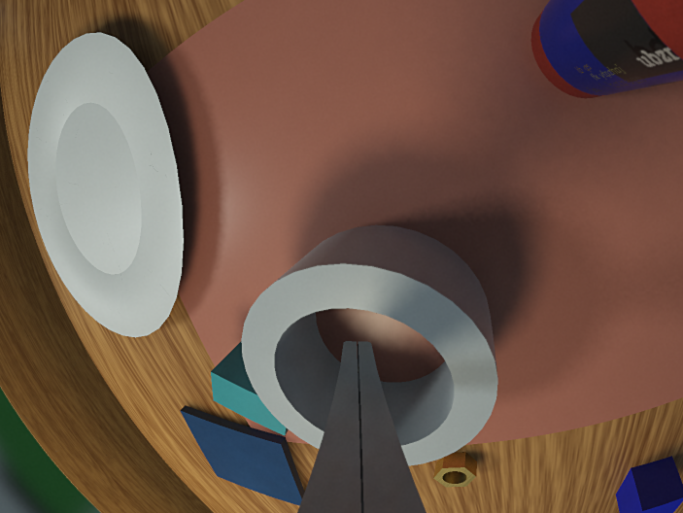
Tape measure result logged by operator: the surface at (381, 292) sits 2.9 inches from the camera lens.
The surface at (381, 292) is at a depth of 2.9 inches.
